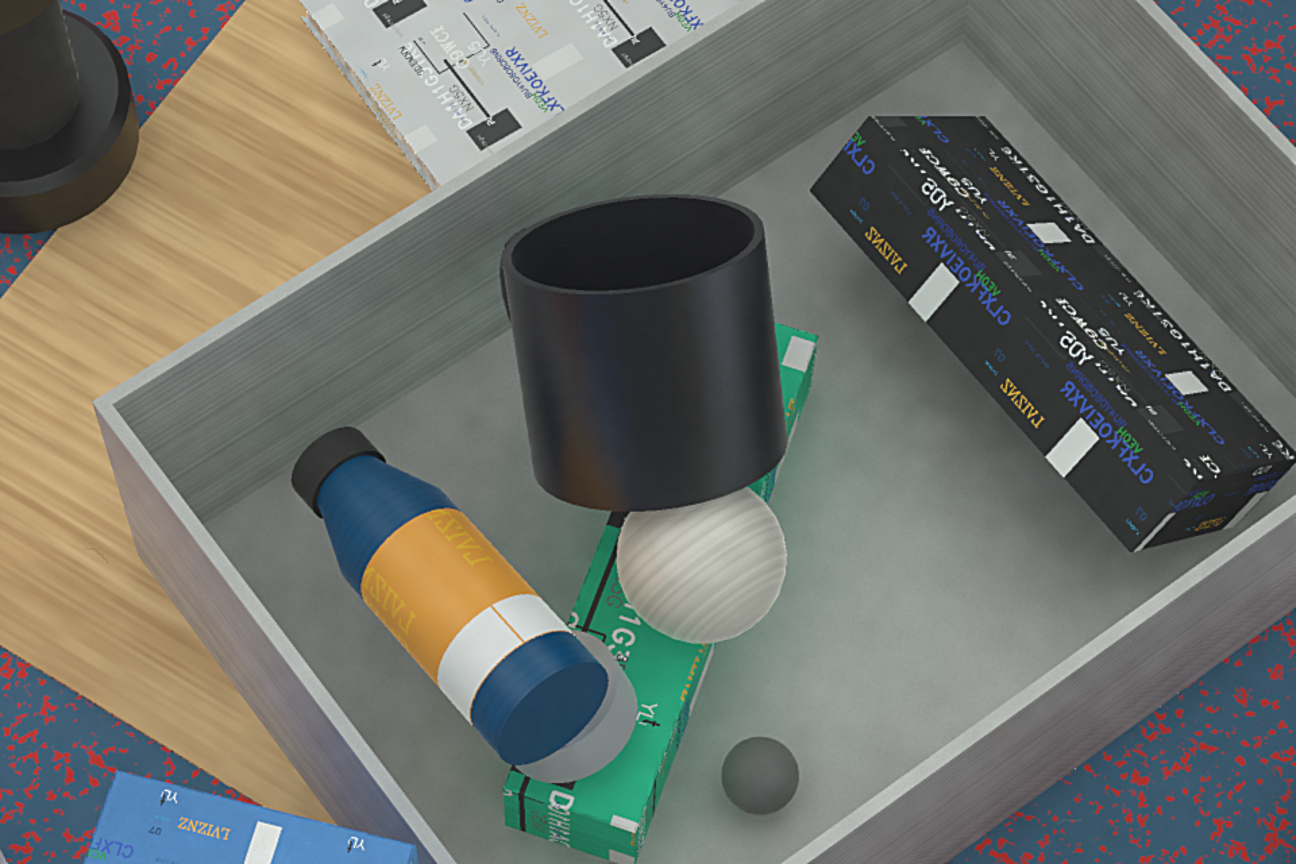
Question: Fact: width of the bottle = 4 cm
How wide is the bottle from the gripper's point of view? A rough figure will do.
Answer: 4 cm

